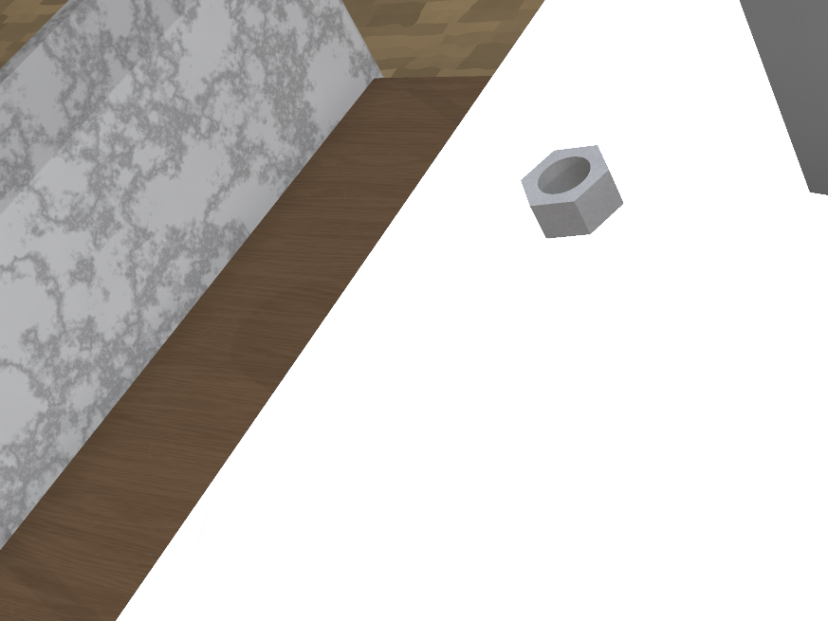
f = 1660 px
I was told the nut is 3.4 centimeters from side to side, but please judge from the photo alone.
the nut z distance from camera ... 36.8 centimeters.
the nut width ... 1.9 centimeters.
